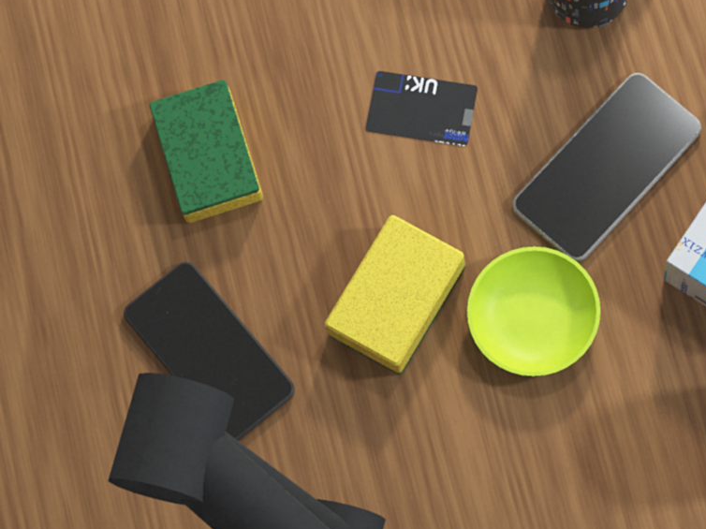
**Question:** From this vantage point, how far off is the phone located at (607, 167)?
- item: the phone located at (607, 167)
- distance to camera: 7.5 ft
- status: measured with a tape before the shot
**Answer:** 7.5 ft

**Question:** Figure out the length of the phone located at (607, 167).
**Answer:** 0.6 ft

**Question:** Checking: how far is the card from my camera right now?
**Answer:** 7.6 ft

